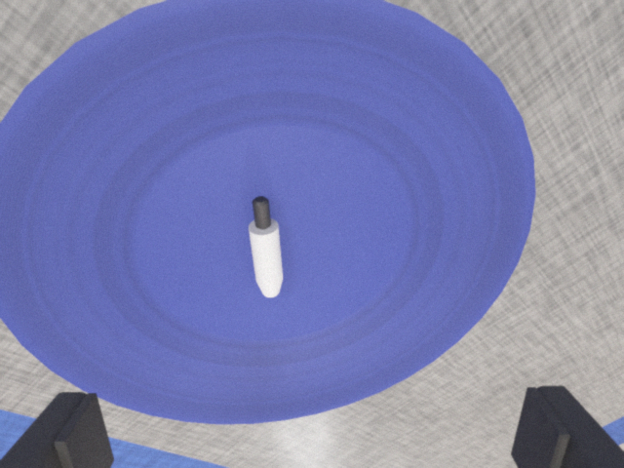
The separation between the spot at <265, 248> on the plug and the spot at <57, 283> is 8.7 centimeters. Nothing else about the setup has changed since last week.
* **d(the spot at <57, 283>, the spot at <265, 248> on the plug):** 8.7 centimeters
